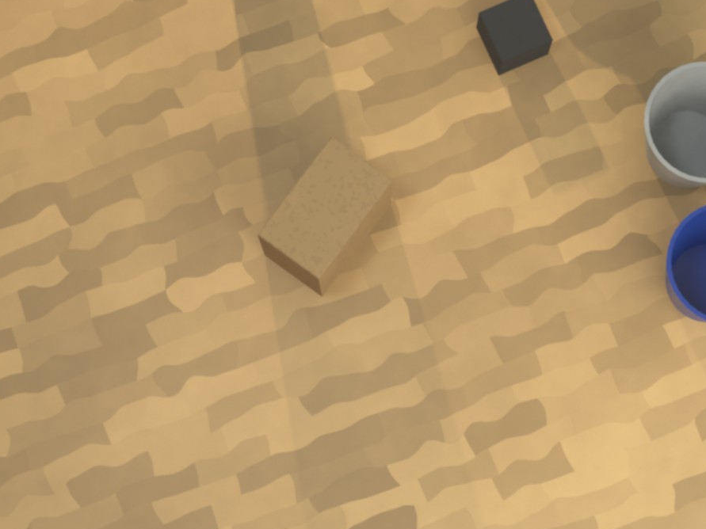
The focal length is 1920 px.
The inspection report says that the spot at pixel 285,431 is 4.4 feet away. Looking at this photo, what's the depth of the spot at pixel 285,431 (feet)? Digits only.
4.4
